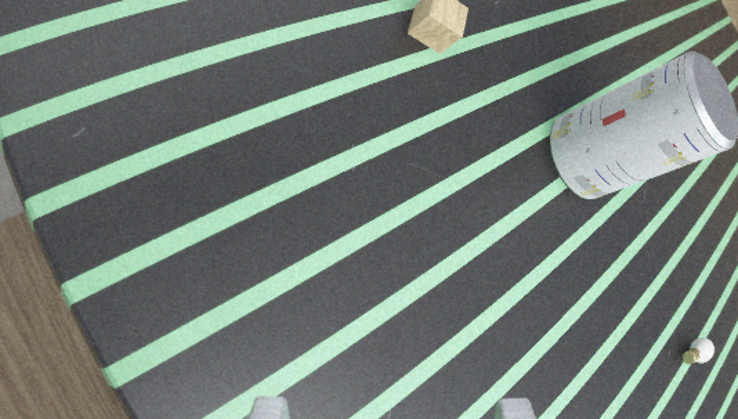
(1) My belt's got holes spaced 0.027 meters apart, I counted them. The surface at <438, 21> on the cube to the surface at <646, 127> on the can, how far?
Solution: Taking depth into account, the surface at <438, 21> on the cube and the surface at <646, 127> on the can are 0.143 meters apart.
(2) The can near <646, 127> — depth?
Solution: The can near <646, 127> is at a depth of 0.324 meters.
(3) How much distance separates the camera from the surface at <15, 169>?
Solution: The z-distance from the camera to the surface at <15, 169> is 0.217 meters.
